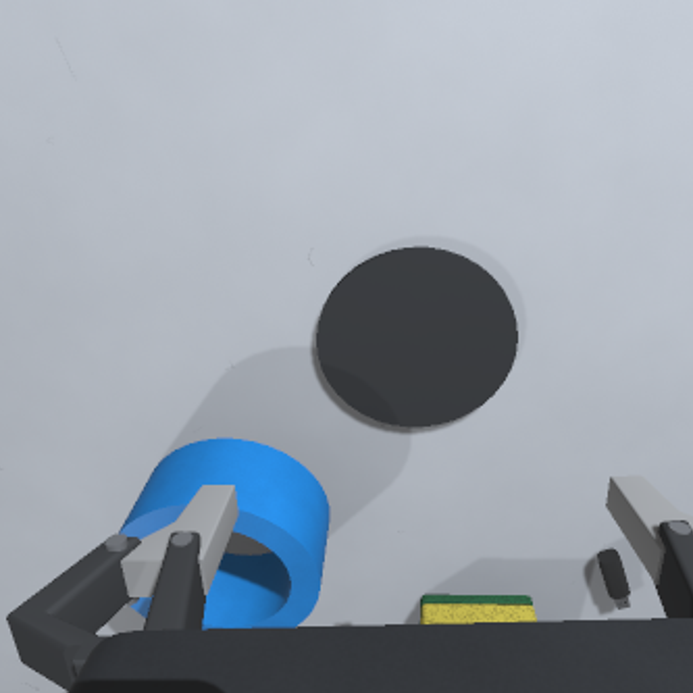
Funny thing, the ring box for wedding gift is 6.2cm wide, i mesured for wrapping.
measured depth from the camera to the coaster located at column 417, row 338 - 25.6cm
